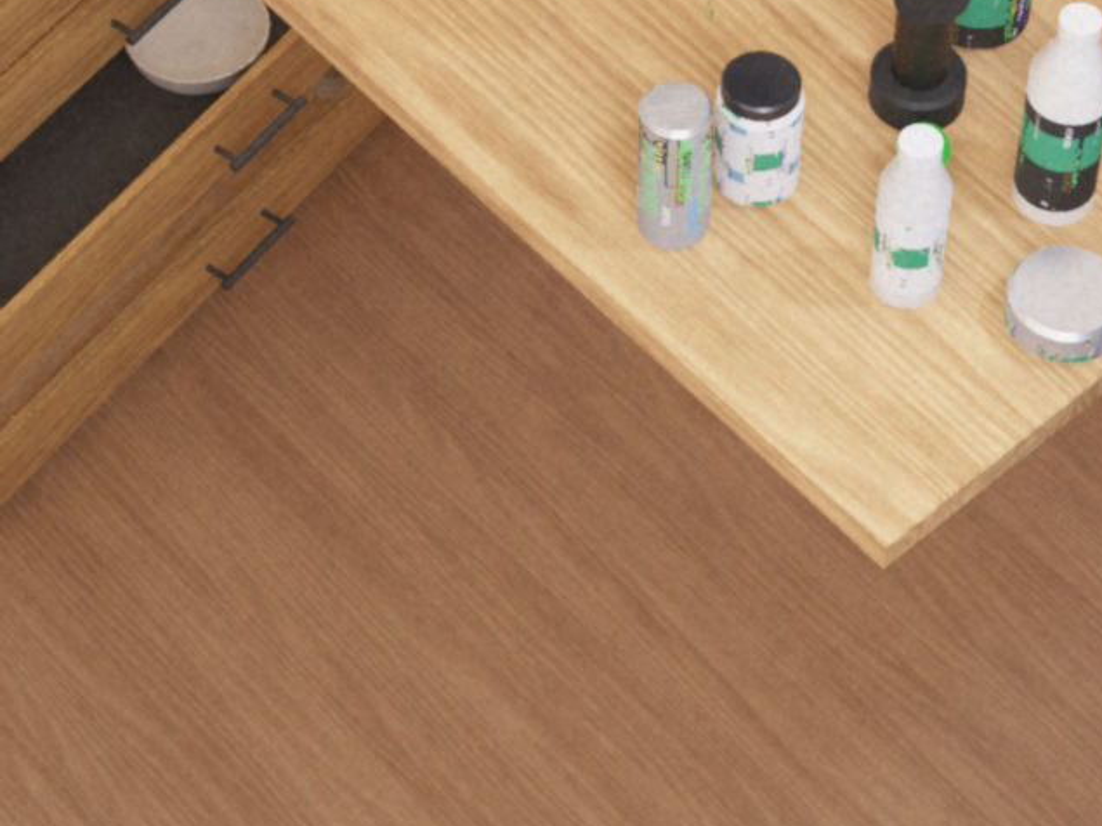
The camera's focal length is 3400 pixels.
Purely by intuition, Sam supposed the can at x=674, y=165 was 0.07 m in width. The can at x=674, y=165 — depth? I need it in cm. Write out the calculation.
Actual span ≈ 5.1 cm
Endpoints: (637, 164), (710, 166)
Apparent span = sqrt((710 - 637)^2 + (166 - 164)^2) = 73 px
Distance = focal length * actual span / apparent span = 3400 * 5.1 / 73 = 237.5 cm
